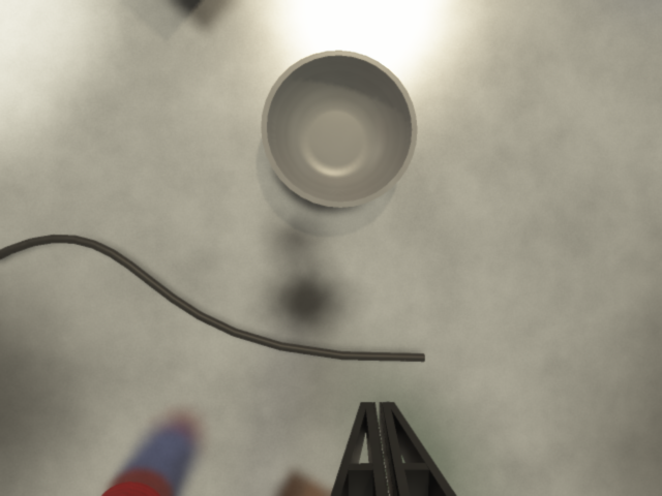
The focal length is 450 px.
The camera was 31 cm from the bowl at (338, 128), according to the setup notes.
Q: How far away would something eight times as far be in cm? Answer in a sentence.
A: It works out to 248 centimeters.
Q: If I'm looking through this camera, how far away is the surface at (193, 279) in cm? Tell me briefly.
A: 30.9 centimeters from the camera.
